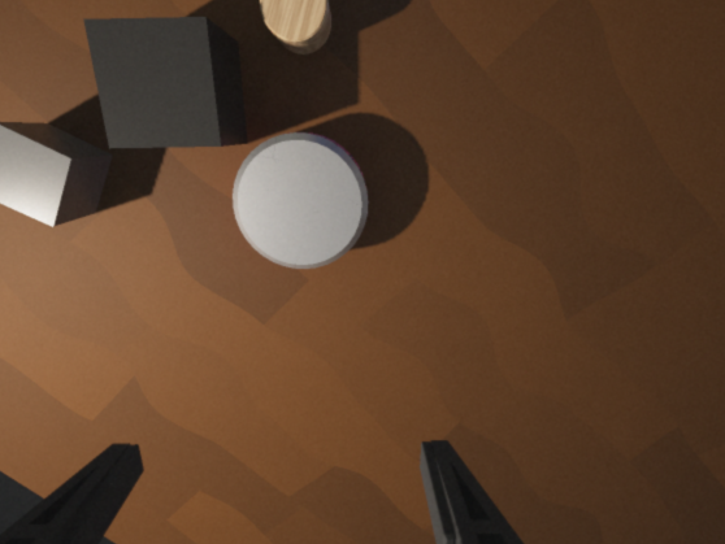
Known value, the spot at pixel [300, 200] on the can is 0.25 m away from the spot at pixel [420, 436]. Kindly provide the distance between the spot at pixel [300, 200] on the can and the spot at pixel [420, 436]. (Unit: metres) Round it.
0.25

